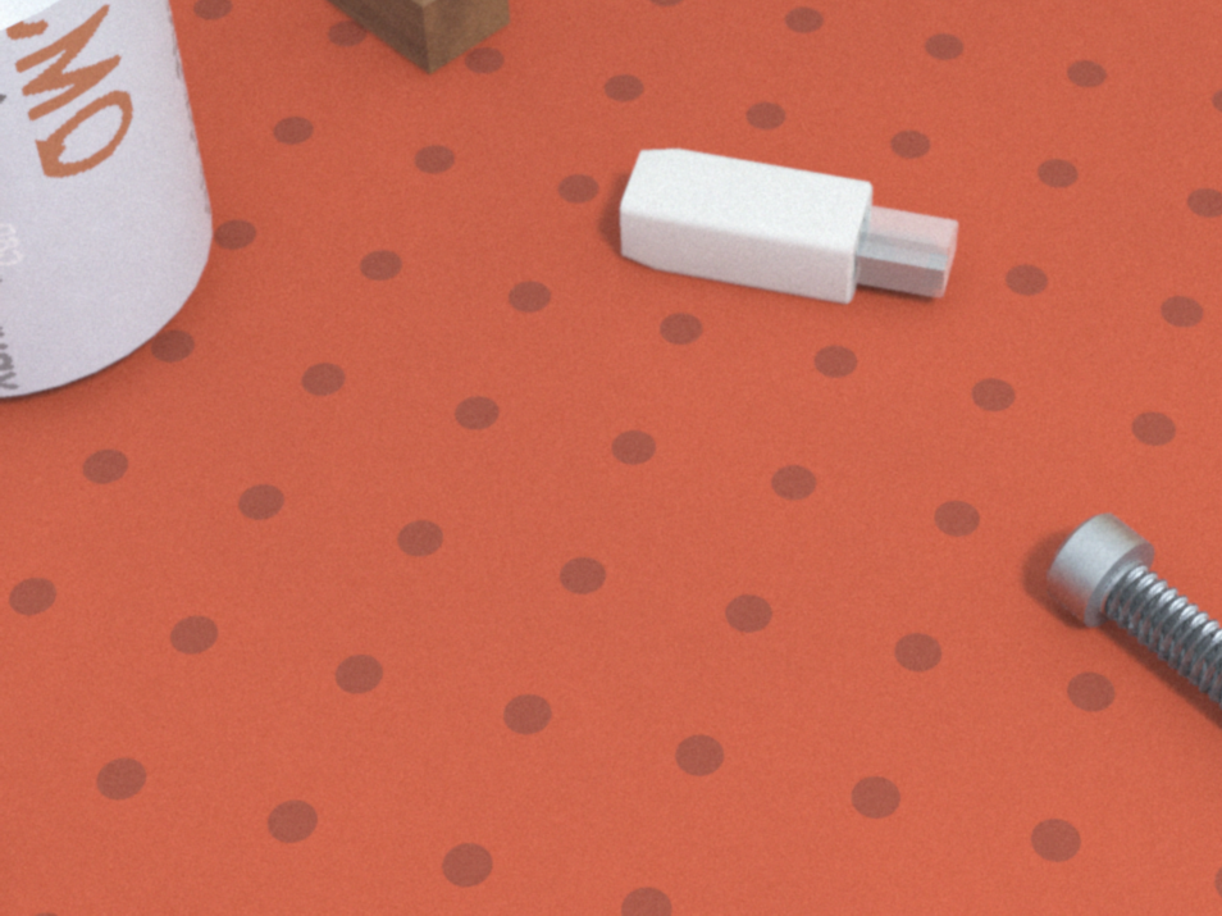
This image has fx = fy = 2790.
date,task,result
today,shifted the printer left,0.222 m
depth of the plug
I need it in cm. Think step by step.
Real span ≈ 5.5 cm
Edges: (623, 201), (952, 260)
Span in pixels = √((952 − 623)² + (260 − 201)²) = 334 px
Distance = focal length × real span / span in pixels = 2790 × 5.5 / 334 = 45.9 cm
